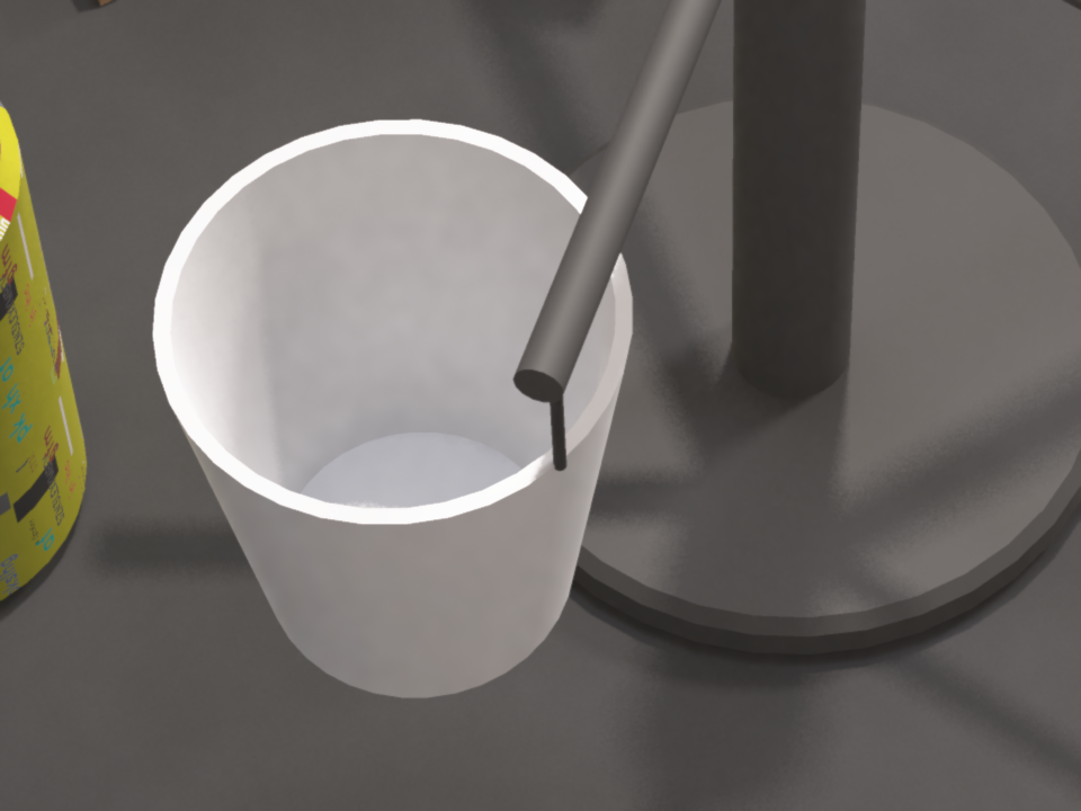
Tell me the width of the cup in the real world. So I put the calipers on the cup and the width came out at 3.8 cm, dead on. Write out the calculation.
Actual size ~ 3.8 cm (from the question)
No estimate is needed, so the answer is 3.8 cm.
